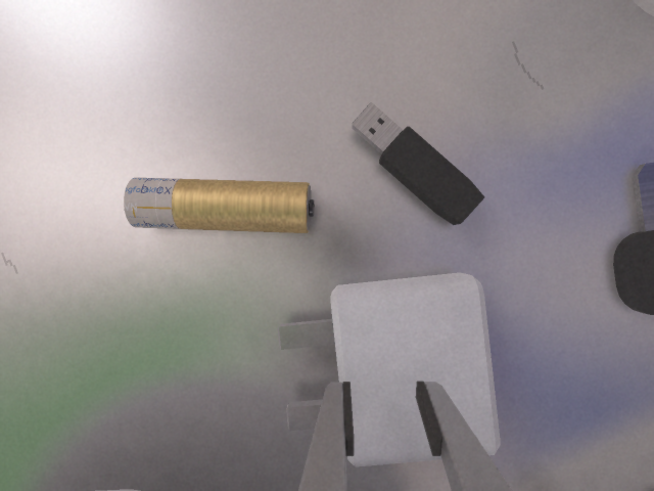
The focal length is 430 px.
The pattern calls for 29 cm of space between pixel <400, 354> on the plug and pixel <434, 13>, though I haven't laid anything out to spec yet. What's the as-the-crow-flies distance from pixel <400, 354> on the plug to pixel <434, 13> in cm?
~9.8 centimetres
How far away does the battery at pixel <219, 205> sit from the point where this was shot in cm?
~11.5 centimetres
